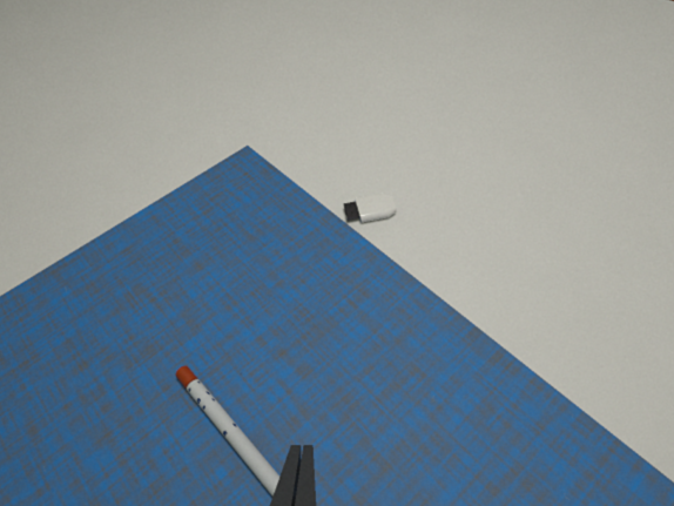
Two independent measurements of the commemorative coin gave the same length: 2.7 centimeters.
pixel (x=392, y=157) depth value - 37.6 centimeters
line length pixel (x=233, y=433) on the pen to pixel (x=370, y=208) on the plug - 17.2 centimeters
